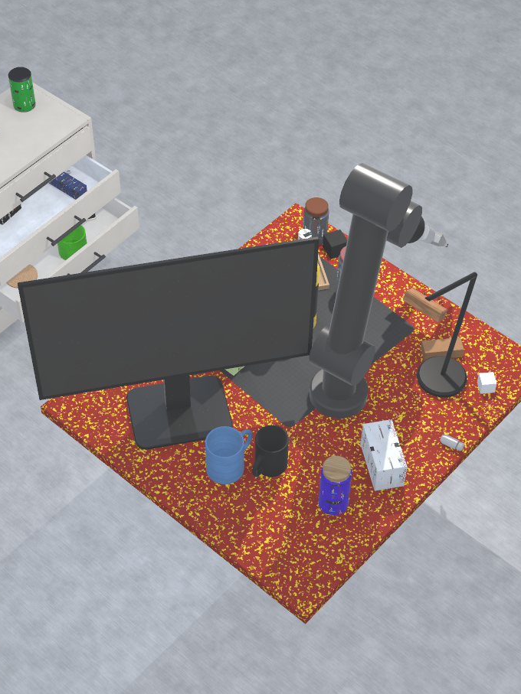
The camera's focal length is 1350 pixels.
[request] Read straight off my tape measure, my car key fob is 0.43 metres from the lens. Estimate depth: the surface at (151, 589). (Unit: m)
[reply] 3.62
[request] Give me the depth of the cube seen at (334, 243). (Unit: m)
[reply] 3.32
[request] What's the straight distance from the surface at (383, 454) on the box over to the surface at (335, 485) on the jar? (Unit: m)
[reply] 0.16
